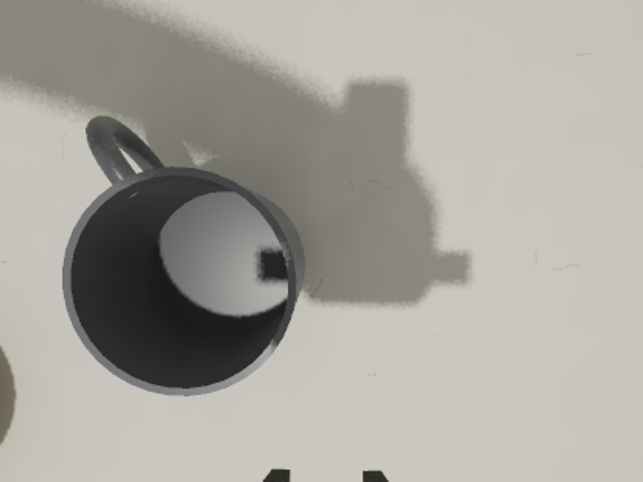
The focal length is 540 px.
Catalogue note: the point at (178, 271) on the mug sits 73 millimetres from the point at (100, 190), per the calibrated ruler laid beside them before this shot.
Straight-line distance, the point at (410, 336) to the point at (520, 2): 233 millimetres.
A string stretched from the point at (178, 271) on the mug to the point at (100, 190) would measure 73 millimetres.
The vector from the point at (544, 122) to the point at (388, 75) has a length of 109 millimetres.
